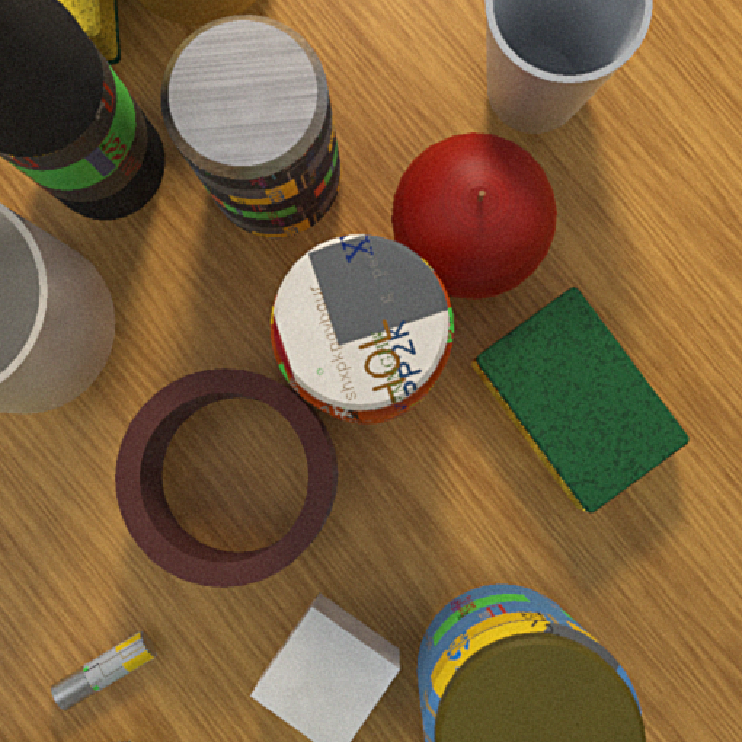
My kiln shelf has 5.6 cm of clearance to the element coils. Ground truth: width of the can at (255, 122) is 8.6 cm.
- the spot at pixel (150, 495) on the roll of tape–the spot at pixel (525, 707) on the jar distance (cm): 28.1
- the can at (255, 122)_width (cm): 8.6
